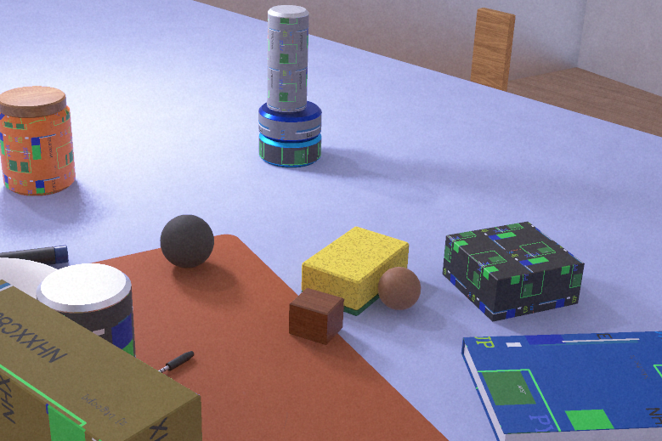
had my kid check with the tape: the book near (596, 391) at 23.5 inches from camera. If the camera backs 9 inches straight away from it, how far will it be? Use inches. 32.5 inches.
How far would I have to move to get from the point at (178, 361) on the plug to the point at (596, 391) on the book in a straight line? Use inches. Around 10.5 inches.
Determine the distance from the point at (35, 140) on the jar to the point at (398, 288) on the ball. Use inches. Around 14.1 inches.
